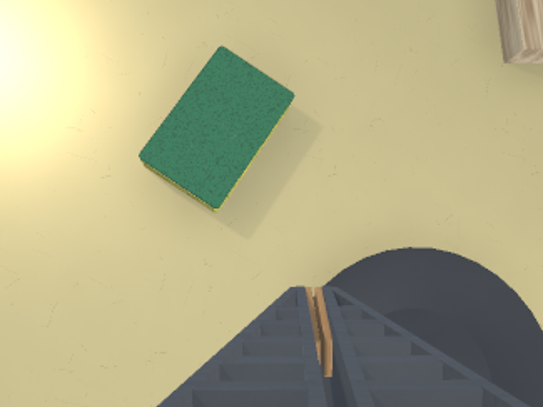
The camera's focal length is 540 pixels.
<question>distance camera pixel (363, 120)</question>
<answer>41 cm</answer>
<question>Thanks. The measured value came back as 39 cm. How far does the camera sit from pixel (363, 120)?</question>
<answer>39 cm</answer>
